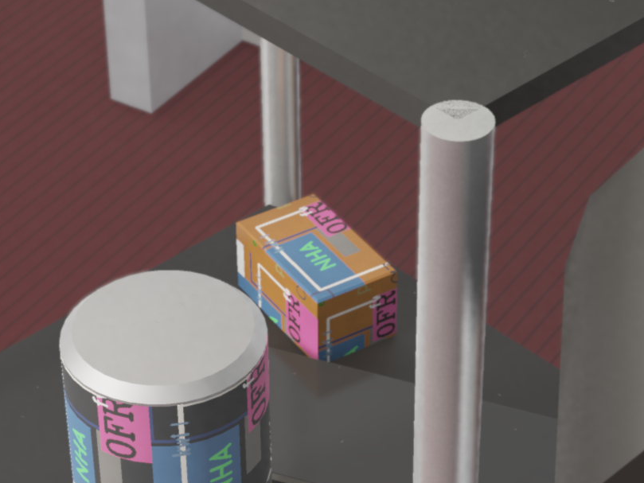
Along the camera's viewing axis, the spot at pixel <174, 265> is 93.4 cm out.
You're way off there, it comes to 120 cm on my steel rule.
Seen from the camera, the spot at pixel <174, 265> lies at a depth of 120 cm.
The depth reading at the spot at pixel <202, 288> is 93 cm.
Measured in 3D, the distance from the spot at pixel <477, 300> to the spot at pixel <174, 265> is 56.7 cm.
